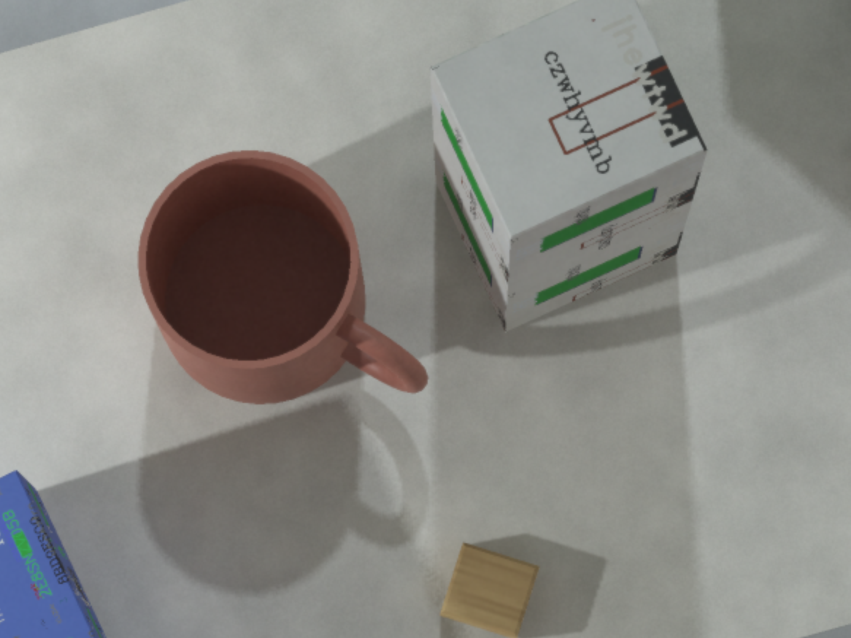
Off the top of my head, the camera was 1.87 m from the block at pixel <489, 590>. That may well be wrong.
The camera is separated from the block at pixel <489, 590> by 1.65 m.
